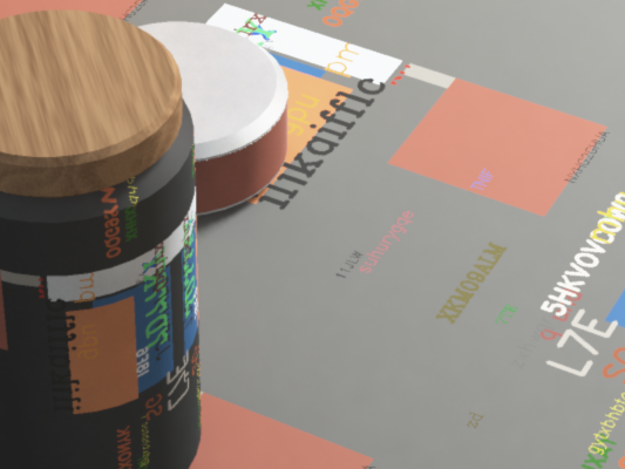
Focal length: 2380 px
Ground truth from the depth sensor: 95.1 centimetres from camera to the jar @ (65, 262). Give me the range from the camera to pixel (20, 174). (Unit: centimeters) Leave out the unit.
92.8

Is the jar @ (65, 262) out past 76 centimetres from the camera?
Yes

